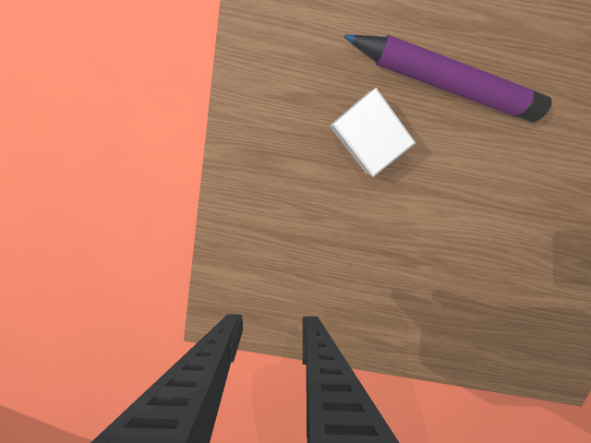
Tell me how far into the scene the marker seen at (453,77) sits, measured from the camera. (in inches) 7.4
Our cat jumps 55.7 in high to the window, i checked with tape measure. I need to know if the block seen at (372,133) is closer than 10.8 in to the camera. yes
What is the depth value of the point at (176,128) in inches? 8.5
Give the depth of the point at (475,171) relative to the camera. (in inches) 8.7
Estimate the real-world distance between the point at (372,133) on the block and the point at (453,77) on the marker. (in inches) 2.4
